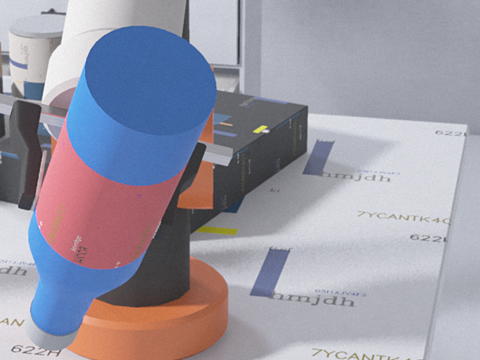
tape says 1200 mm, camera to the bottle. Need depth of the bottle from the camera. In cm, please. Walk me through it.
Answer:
Distance from the camera = 120.0 cm (from the question)
There's nothing to calculate: the depth is 120.0 cm.
